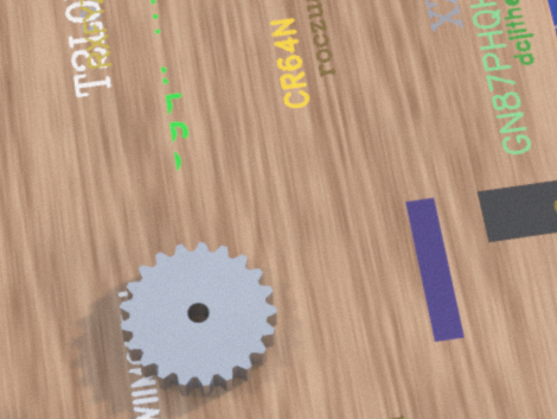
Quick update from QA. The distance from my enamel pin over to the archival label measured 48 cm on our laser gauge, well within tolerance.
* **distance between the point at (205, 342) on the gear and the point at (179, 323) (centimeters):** 1.1
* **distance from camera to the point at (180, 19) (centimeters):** 75.9
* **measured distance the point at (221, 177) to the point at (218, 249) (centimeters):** 3.5
